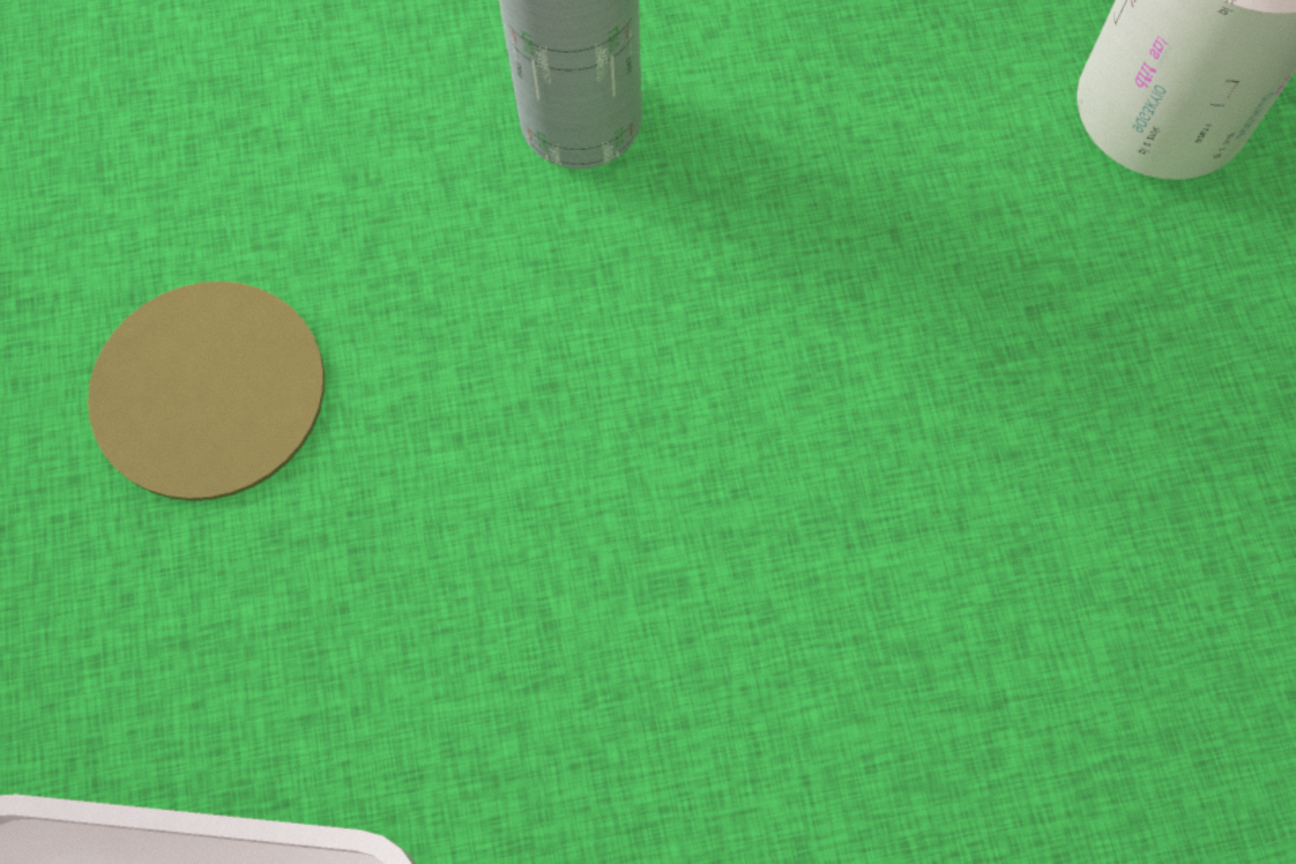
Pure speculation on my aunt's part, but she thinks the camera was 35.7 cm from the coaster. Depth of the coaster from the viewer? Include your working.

Physical size ~ 9.4 cm
Edges: (122, 475), (290, 307)
Size in the image = sqrt((290 - 122)**2 + (475 - 307)**2) = 238 px
Focal length ~ 1430 px
Distance = focal length * physical size / size in the image = 1430 * 9.4 / 238 = 56.5 cm
